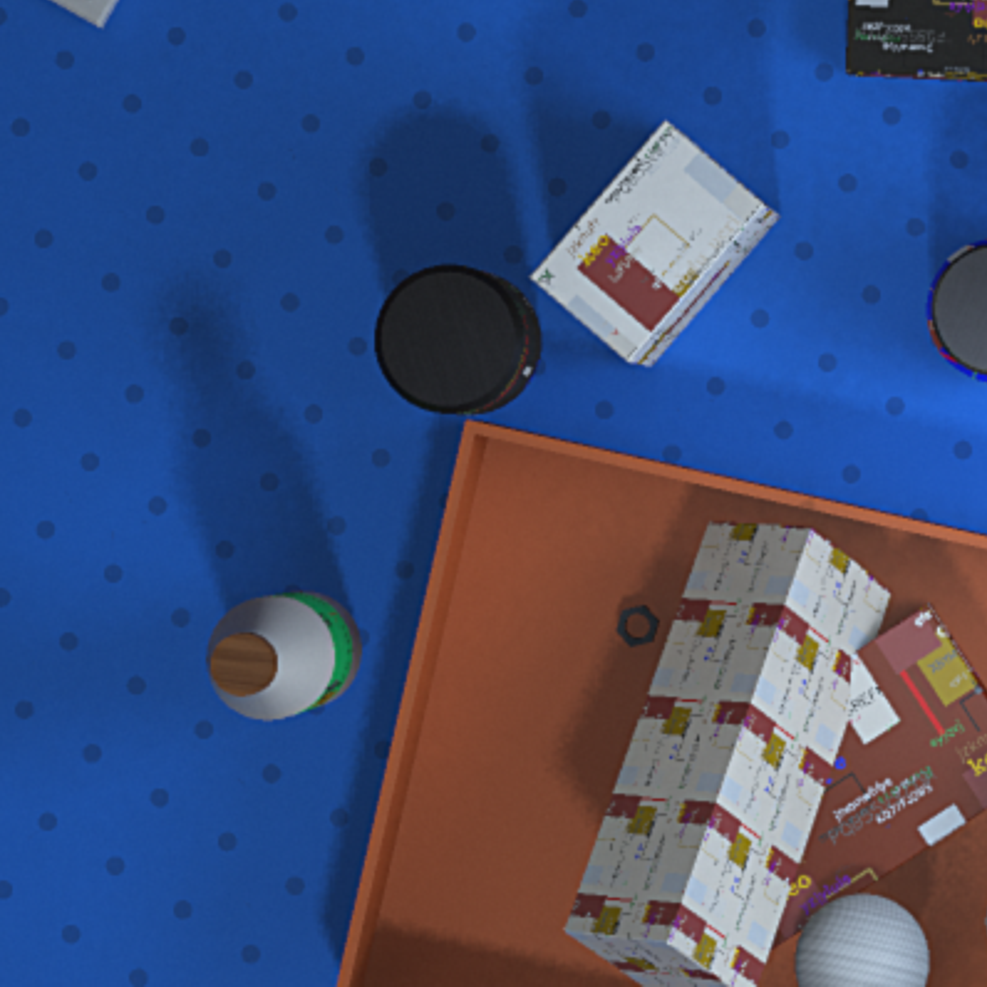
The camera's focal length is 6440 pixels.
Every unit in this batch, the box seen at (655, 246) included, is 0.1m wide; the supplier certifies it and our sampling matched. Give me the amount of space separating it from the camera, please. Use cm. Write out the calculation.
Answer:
Physical size ≈ 10.0 cm, as given
Edges: (588, 324), (722, 168)
Apparent size = √((722 − 588)² + (324 − 168)²) = 206 px
Depth = focal length × physical size / apparent size = 6440 × 10.0 / 206 = 312.6 cm
